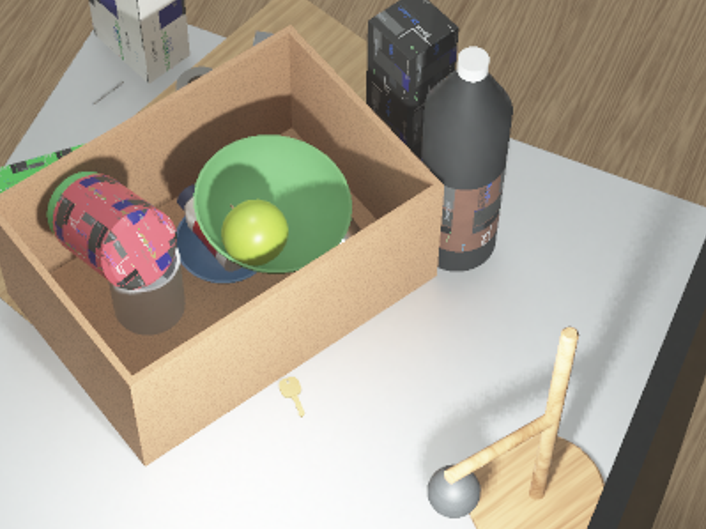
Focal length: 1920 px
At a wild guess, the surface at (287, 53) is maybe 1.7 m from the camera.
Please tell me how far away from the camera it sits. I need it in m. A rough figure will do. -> Approximately 2.1 m.
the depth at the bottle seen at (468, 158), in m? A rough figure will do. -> Approximately 1.9 m.
